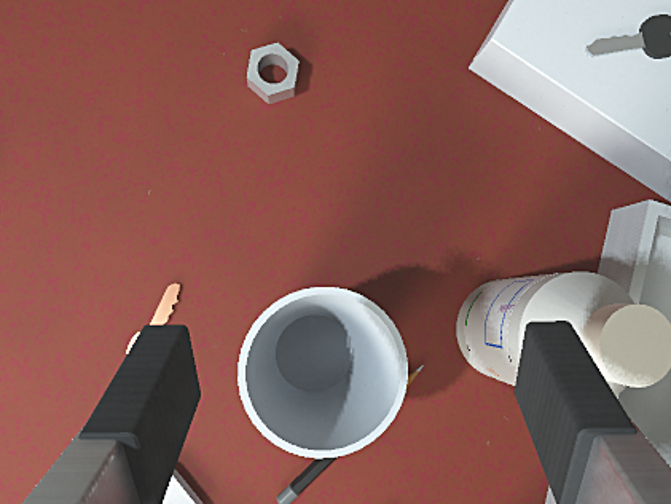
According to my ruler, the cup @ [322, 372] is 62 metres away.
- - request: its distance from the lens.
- I think there's been a mix-up: it looks like 0.296 metres, not 62 metres.
